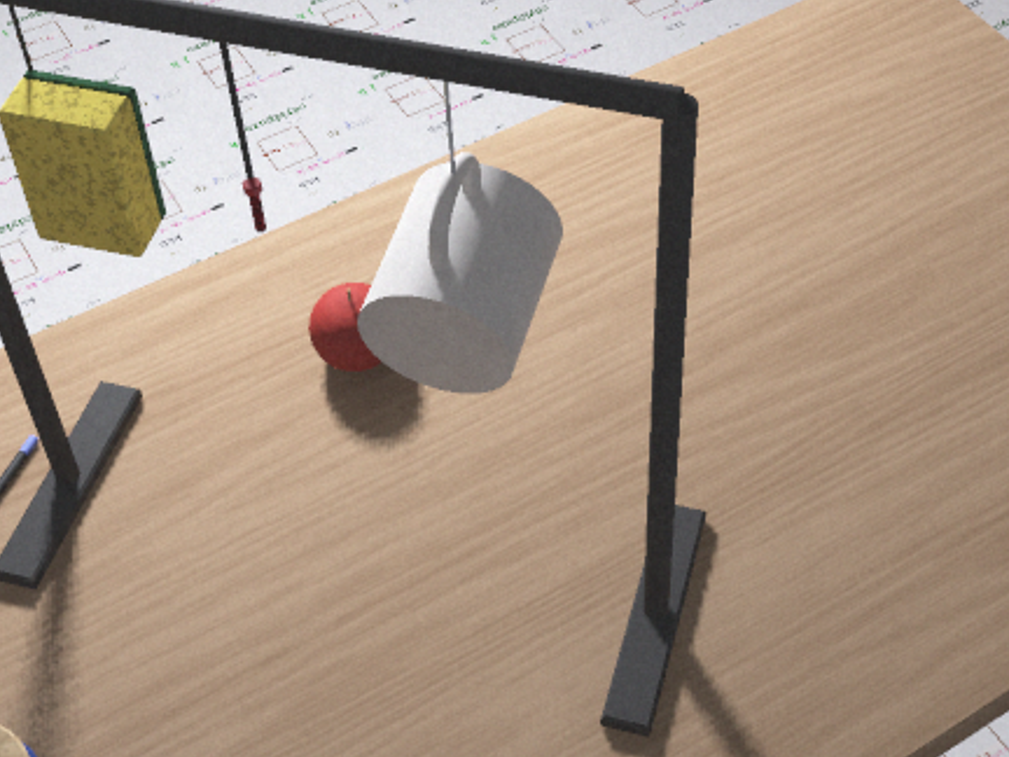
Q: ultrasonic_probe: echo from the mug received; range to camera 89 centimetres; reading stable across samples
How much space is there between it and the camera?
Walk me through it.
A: Depth ≈ 89.0 cm (as stated)
No estimate is needed, so the answer is 89.0 cm.
